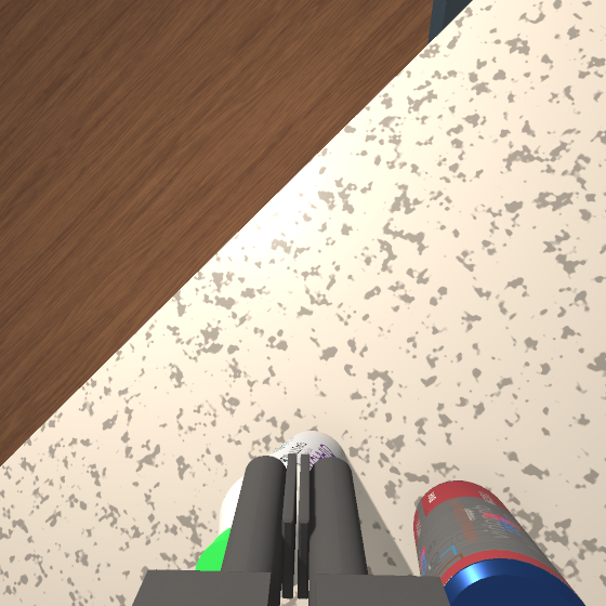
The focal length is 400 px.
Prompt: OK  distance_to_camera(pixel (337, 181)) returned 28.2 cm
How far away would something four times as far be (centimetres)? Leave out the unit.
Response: 112.8

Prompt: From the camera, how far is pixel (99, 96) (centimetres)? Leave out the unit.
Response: 134.2

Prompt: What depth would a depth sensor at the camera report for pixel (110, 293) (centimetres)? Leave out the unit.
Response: 122.3

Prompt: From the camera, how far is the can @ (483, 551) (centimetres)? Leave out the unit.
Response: 14.9

